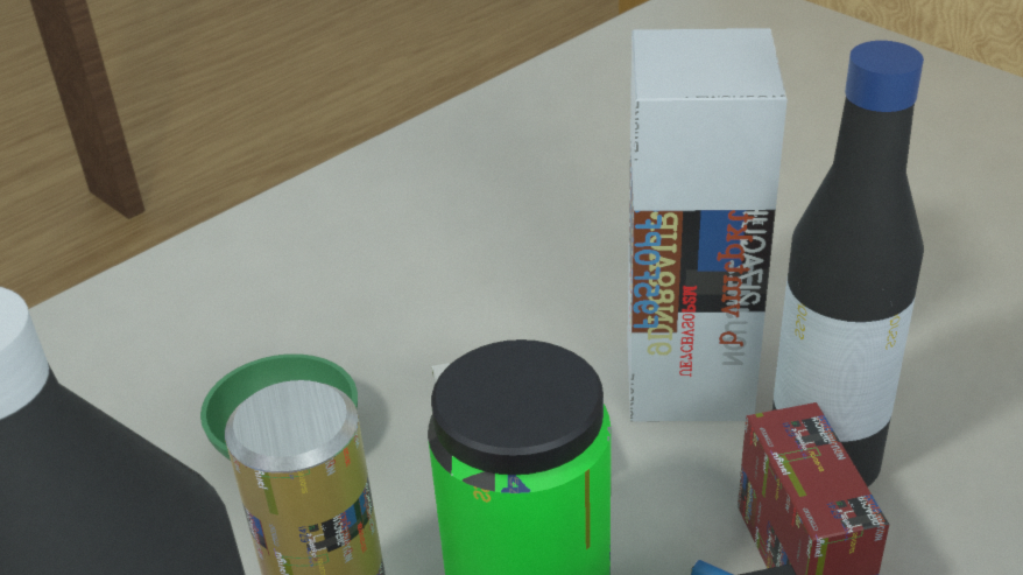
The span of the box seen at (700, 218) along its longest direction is 207 millimeters.
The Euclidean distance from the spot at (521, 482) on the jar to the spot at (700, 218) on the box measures 180 millimeters.
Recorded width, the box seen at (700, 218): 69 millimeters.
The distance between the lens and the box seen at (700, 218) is 618 millimeters.
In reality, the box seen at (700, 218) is 69 millimeters wide.
